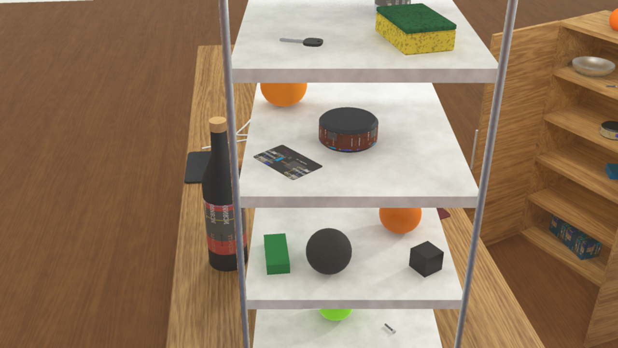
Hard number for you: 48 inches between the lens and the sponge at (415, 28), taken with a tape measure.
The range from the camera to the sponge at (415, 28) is 48 inches.
